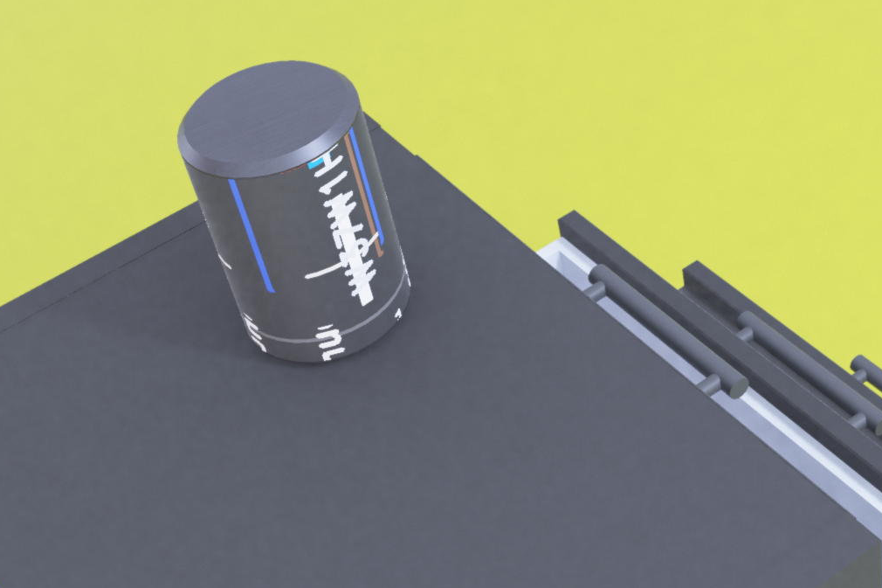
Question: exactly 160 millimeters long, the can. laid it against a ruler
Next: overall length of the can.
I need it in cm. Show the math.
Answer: True span = 16.0 cm (given)
Answer: 16.0 cm
